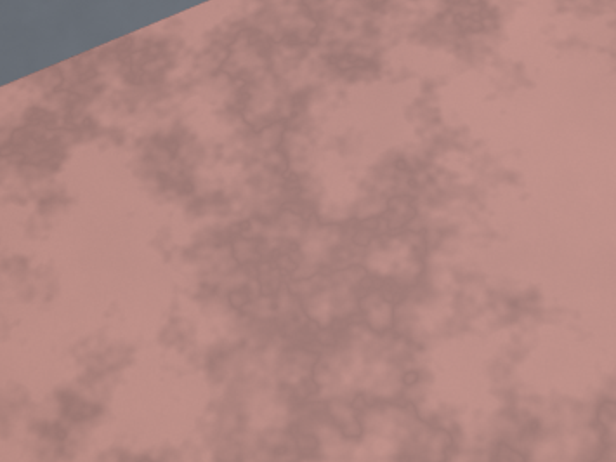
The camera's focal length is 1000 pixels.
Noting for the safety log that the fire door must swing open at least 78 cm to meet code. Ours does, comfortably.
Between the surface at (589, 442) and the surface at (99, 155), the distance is 15 cm.
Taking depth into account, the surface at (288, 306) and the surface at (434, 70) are 8 cm apart.
